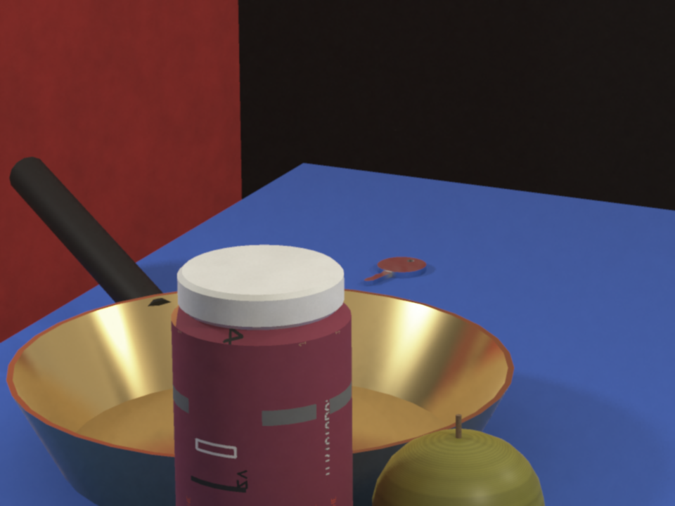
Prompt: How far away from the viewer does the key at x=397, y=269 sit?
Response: 1.75 m

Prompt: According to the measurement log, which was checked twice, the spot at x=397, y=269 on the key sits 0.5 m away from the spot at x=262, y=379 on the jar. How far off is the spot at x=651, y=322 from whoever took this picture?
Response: 1.69 m

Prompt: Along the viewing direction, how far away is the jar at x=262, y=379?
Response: 1.27 m

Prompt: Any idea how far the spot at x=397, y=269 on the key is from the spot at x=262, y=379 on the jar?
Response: 0.5 m

